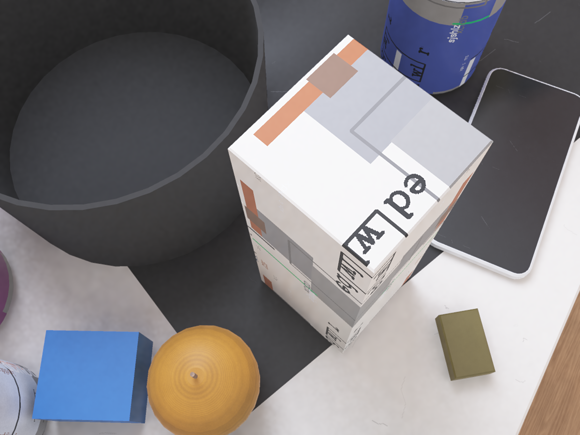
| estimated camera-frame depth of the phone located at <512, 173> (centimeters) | 43.2 |
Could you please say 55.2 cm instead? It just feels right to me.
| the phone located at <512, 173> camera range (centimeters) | 43.2 |
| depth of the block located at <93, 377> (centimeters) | 36.2 |
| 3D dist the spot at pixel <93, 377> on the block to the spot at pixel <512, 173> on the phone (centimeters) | 30.7 |
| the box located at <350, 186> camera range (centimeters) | 22.6 |
